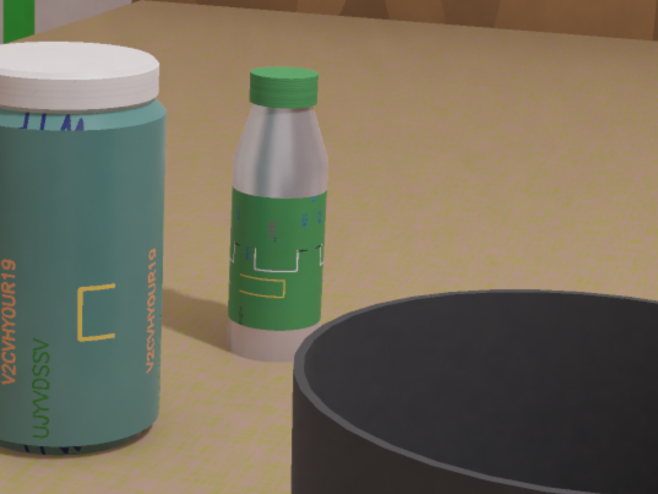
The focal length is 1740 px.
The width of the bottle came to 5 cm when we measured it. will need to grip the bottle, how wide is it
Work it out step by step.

Physical span = 5.0 cm (from the question)
So the width is 5.0 cm.
